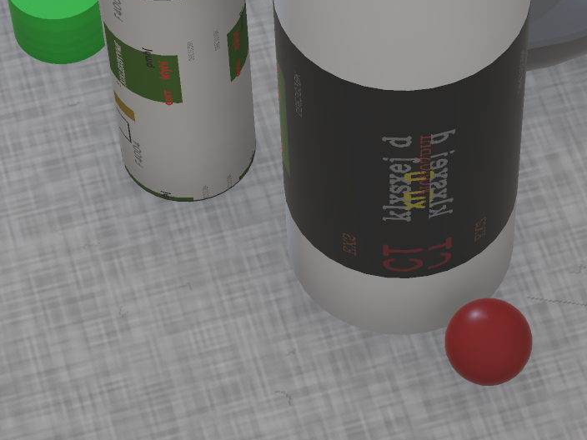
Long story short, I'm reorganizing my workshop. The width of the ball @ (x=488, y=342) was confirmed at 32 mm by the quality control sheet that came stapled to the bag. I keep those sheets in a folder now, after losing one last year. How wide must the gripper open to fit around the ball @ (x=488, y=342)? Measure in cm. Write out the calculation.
True size: about 3.2 cm, as given
So the width is 3.2 cm.
